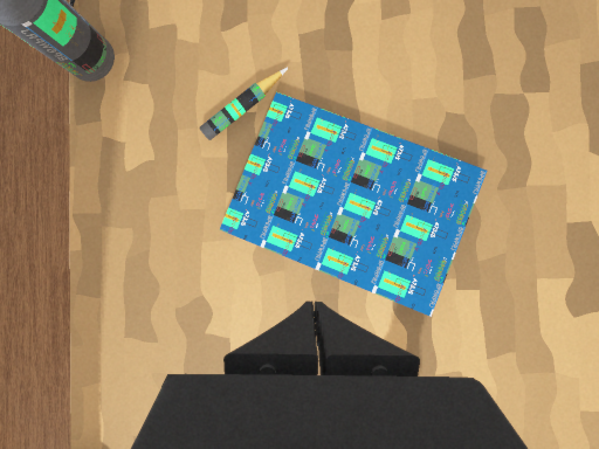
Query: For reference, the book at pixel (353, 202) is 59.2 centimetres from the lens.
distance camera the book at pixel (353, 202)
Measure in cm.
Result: 59.2
